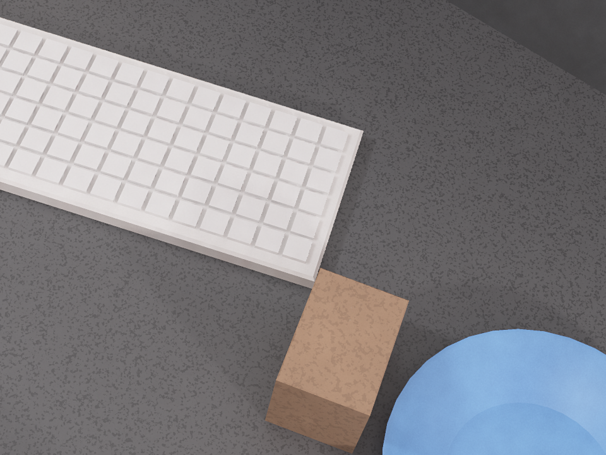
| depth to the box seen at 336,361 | 67.4 cm. |
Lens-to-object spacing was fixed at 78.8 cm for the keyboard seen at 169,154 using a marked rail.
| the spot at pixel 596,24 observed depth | 84.8 cm. |
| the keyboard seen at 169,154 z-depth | 78.8 cm. |
